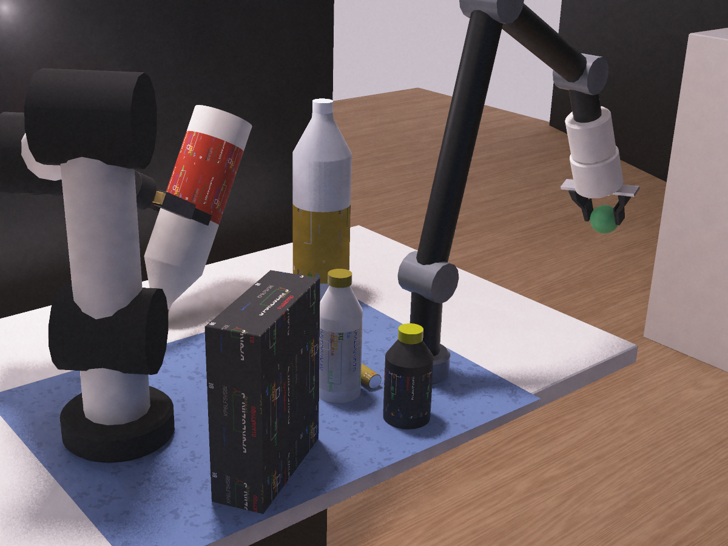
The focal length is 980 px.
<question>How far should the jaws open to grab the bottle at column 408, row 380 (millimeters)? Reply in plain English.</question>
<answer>In reality, the bottle at column 408, row 380 is 57 mm wide.</answer>
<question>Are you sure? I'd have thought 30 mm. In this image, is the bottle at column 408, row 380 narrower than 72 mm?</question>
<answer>yes</answer>
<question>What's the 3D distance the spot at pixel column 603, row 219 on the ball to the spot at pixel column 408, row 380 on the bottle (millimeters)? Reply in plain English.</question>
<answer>As the crow flies, the spot at pixel column 603, row 219 on the ball to the spot at pixel column 408, row 380 on the bottle is 526 mm.</answer>
